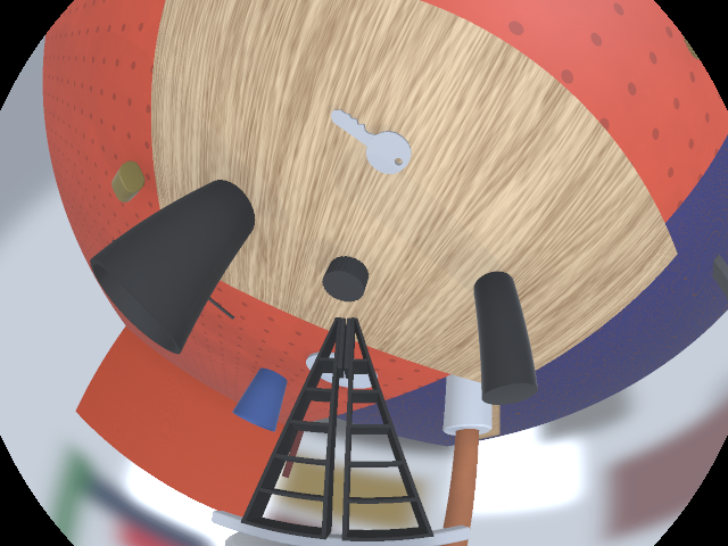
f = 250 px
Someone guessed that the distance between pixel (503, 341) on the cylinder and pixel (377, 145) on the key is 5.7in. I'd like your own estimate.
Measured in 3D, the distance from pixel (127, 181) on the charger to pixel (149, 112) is 2.6in.
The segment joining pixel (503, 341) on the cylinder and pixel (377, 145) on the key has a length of 4.6in.
